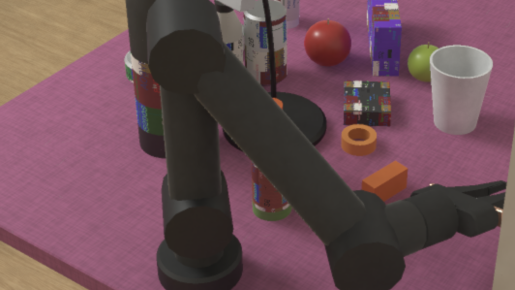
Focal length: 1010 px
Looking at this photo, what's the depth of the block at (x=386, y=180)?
1.34 m
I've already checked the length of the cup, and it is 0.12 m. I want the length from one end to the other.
0.12 m
